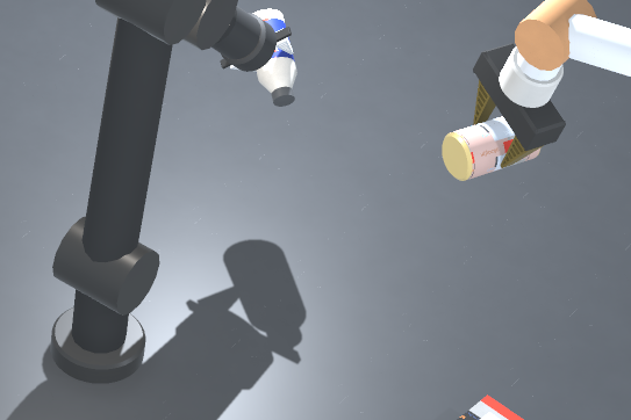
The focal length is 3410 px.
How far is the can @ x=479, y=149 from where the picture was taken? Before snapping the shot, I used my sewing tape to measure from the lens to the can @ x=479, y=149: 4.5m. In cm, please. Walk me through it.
Distance ≈ 450.0 cm (given)
Answer: 450.0 cm
